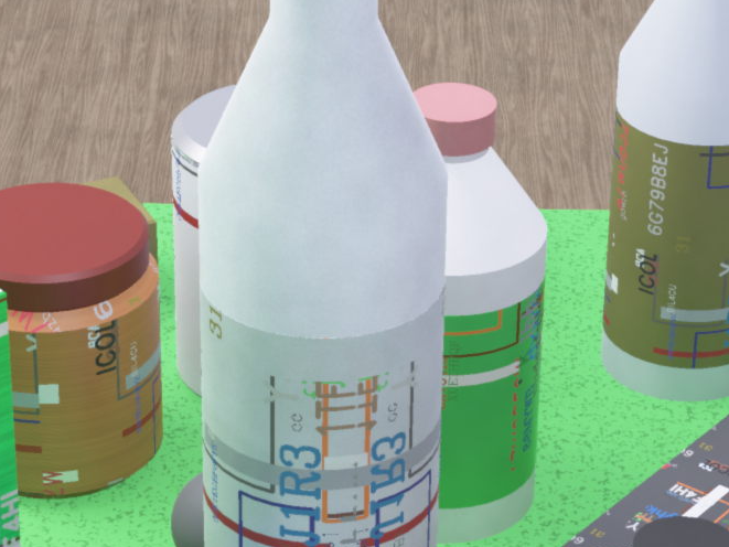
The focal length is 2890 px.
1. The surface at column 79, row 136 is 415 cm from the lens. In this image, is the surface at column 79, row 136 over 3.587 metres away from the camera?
yes
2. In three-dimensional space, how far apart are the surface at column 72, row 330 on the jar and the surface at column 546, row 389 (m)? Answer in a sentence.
As the crow flies, the surface at column 72, row 330 on the jar to the surface at column 546, row 389 is 0.281 metres.
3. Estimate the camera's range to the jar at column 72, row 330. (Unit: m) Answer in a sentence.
The distance between the lens and the jar at column 72, row 330 is 1.381 metres.
